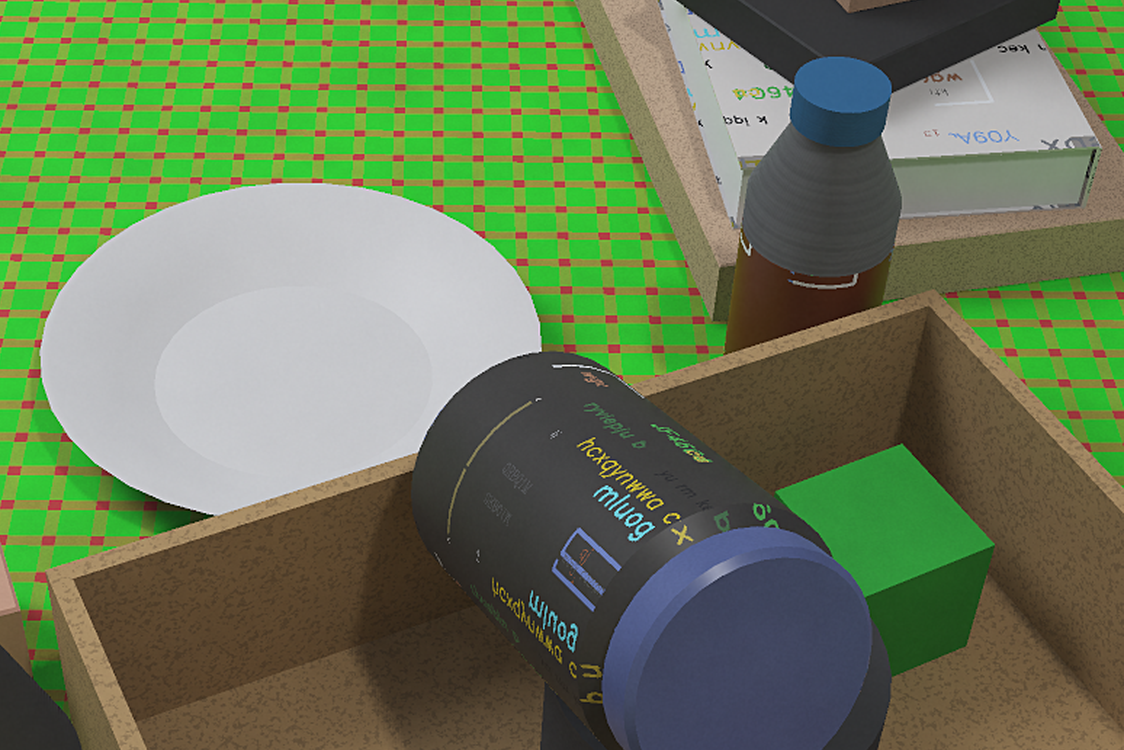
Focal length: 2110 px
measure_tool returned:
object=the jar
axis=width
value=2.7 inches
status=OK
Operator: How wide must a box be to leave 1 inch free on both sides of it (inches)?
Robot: 4.7 inches
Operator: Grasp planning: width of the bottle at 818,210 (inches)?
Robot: 1.8 inches
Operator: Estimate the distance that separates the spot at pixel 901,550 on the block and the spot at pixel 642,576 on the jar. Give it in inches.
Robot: 6.1 inches
